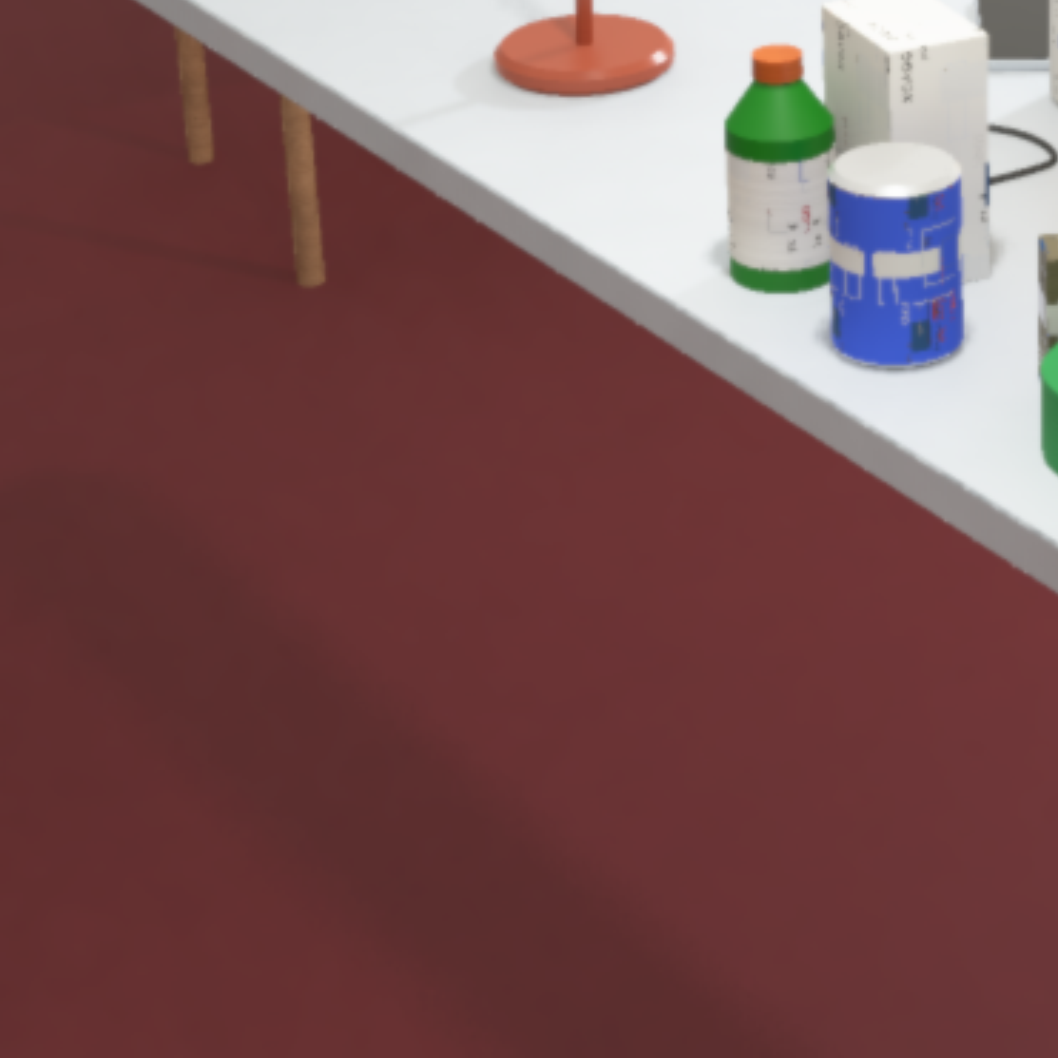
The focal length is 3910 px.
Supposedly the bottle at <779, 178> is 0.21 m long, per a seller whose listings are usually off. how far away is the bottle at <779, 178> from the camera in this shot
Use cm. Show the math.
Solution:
True span ~ 14.4 cm
Endpoints: (779, 44), (779, 292)
Span in pixels = 292 - 44 = 248 px
Depth = focal length * true span / span in pixels = 3910 * 14.4 / 248 = 227.0 cm
